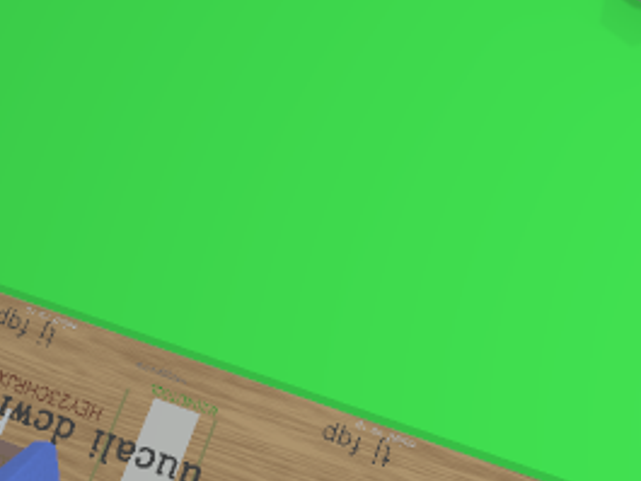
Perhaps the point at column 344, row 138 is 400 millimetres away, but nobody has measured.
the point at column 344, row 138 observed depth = 317 millimetres.
